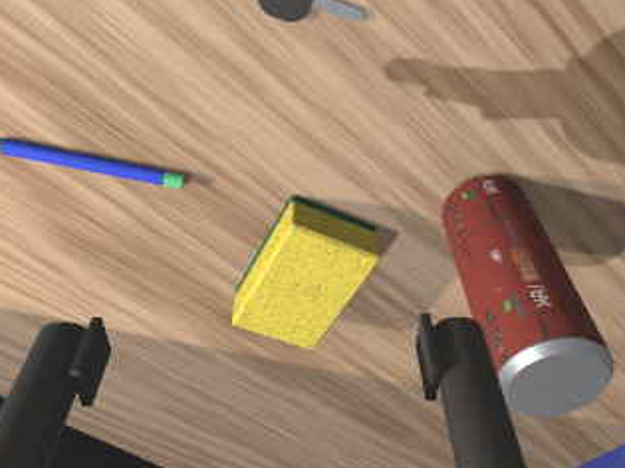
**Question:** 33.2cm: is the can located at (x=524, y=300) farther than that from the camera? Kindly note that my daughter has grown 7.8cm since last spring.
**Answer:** No

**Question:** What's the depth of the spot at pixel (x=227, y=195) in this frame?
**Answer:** I'd estimate 36cm.

